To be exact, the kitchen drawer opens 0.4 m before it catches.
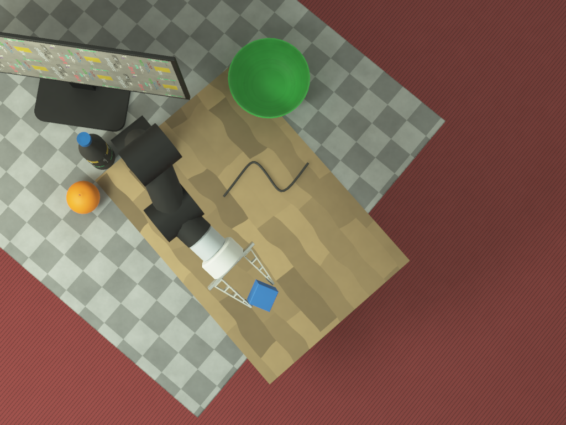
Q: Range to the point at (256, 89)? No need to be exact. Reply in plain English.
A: 2.4 m, roughly.
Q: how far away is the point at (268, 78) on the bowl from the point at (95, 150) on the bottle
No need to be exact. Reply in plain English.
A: It comes to 0.5 m.
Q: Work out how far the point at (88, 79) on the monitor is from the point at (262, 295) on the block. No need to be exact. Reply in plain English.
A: My estimate is 0.7 m.
